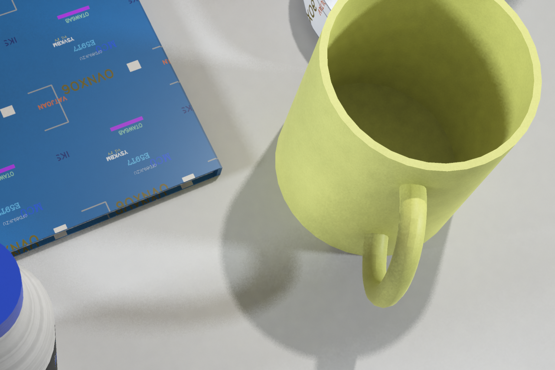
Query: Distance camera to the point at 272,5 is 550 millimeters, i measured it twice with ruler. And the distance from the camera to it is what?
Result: 550 millimeters
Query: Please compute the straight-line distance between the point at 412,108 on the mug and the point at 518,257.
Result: 82 millimeters
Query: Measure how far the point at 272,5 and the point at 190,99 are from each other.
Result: 63 millimeters
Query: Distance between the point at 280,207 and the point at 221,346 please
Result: 67 millimeters
